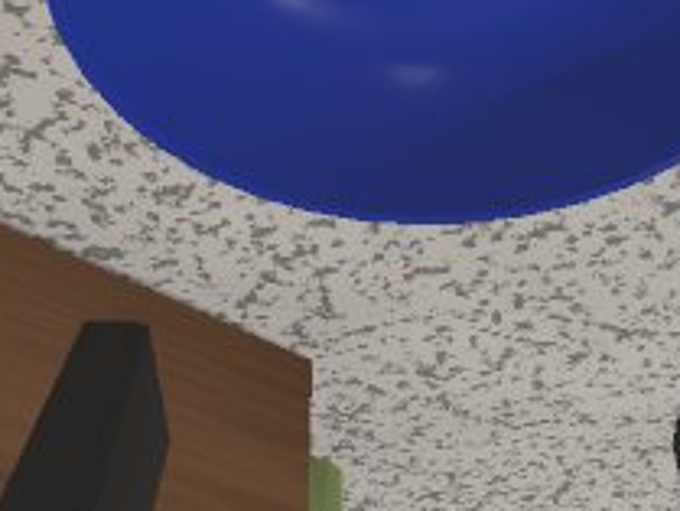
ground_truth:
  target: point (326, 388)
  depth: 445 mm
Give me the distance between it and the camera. 445 mm
